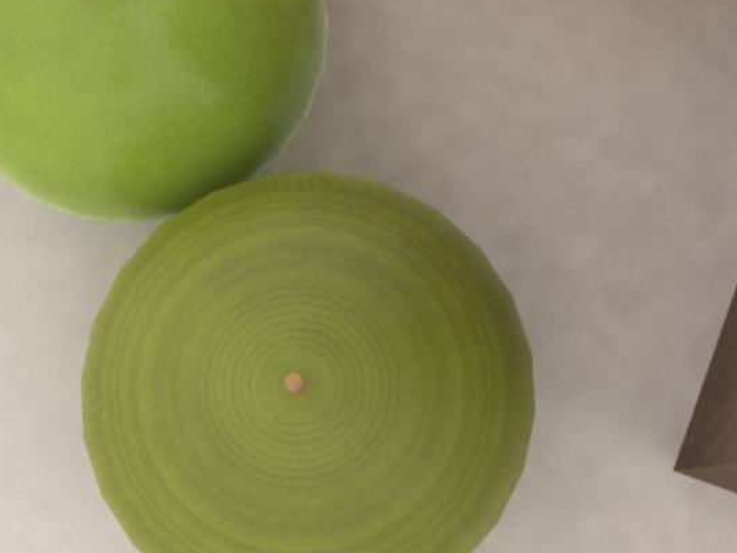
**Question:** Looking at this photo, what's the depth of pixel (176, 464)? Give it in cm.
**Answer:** 31.5cm

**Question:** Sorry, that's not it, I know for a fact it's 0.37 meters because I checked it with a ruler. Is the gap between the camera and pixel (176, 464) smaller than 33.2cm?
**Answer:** no

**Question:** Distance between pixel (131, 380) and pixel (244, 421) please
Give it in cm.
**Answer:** 2.4cm

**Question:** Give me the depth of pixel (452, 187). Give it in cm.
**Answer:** 44.6cm

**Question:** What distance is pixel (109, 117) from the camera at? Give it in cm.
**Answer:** 38.4cm

